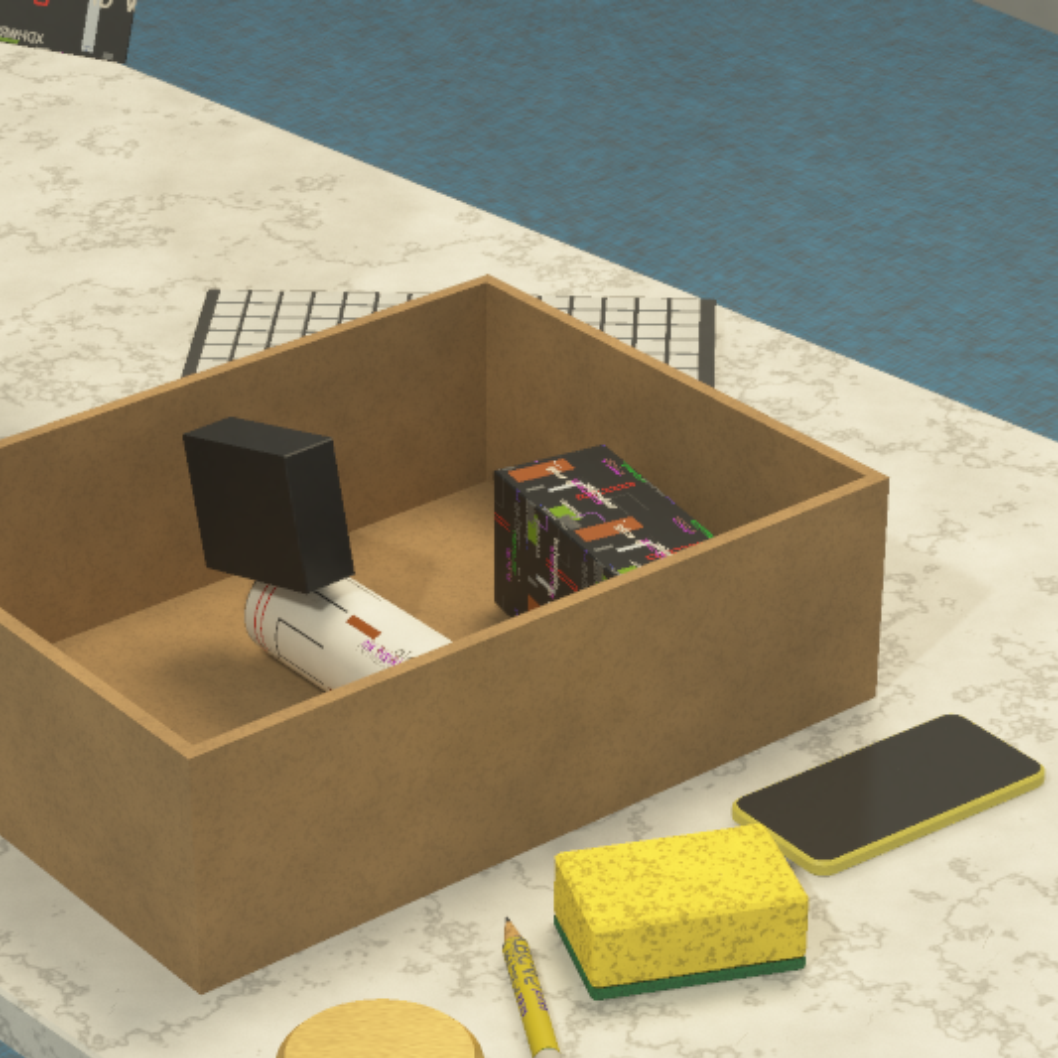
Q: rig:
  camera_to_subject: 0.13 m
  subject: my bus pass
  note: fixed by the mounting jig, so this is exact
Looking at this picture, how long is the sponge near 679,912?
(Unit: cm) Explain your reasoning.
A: Depth ≈ 156.9 cm
Edges: (557, 929), (804, 893)
Apparent span = √((804 - 557)² + (929 - 893)²) = 250 px
Focal length ≈ 3650 px
True span = depth × apparent span / focal length = 156.9 × 250 / 3650 = 10.7 cm
